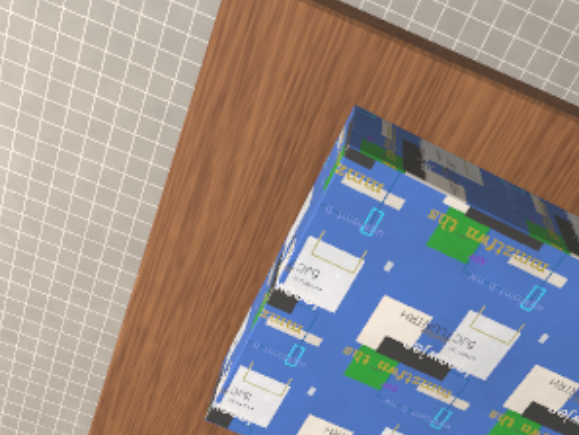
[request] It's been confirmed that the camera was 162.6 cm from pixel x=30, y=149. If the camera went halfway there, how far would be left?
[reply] Going by the figure you gave, it's 81.3 cm.
